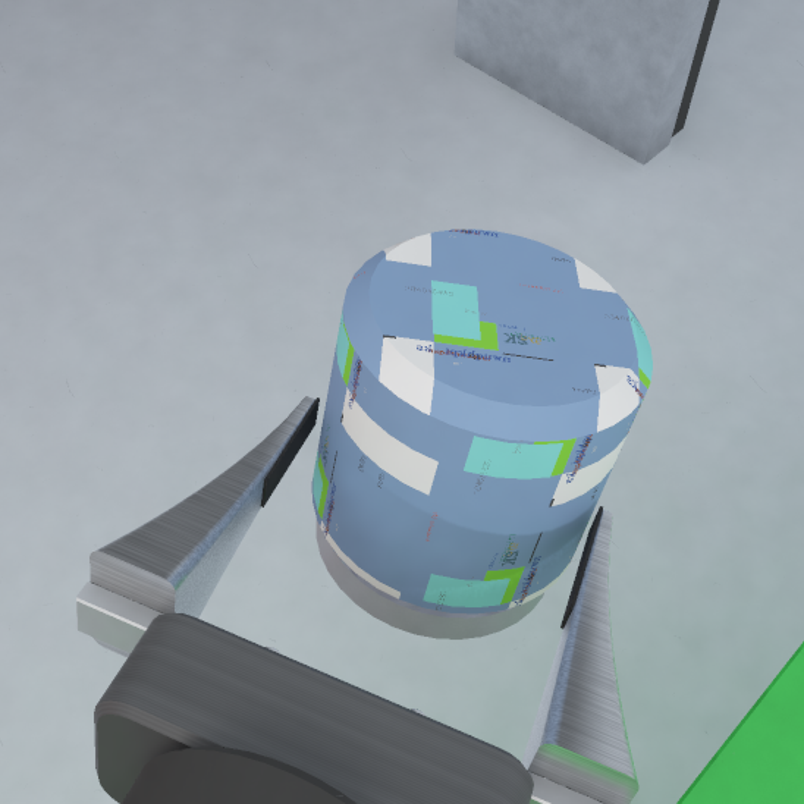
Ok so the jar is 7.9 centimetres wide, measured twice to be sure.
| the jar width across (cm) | 7.9 |
